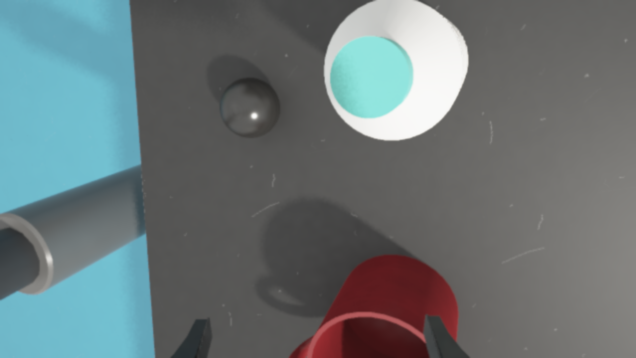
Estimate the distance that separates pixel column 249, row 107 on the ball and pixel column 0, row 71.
131 cm
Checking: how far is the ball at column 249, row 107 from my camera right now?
30.3 cm
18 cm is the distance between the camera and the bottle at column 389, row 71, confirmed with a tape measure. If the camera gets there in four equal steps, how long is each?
4.5 cm
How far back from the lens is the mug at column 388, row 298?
30.9 cm
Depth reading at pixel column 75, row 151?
138.2 cm
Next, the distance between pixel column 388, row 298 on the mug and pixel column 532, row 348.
14.1 cm
